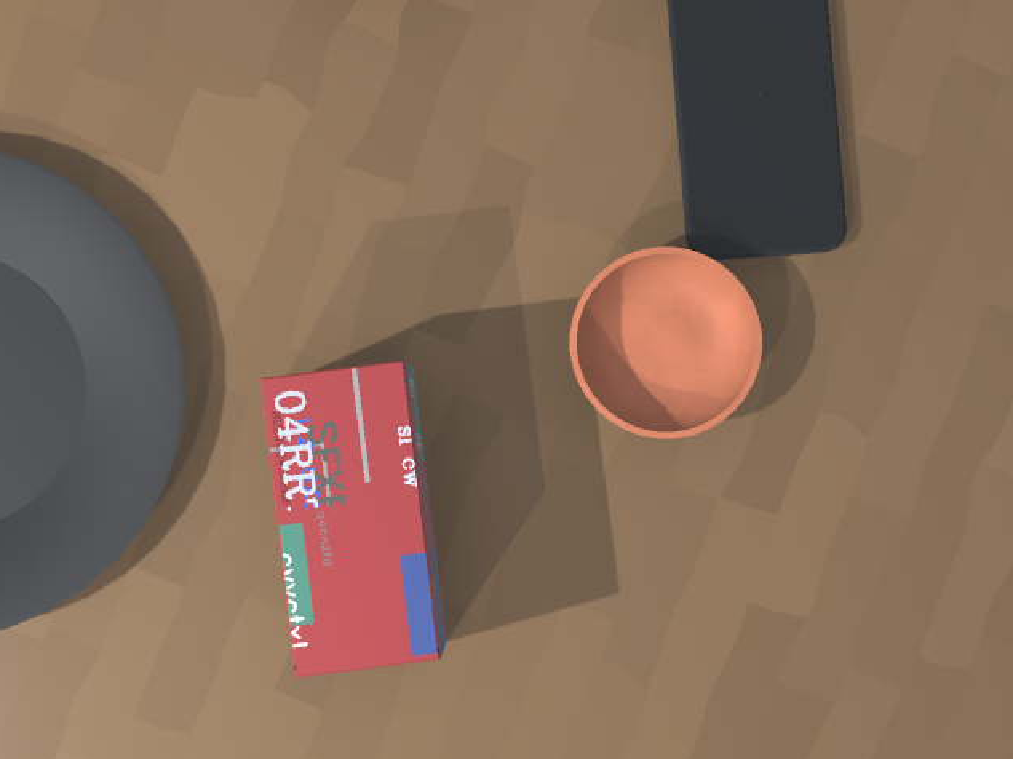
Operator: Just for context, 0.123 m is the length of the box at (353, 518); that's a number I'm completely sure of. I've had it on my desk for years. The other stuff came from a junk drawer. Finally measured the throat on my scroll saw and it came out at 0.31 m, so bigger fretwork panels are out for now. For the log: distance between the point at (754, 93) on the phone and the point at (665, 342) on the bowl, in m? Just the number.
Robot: 0.12
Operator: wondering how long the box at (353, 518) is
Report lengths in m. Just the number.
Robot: 0.123
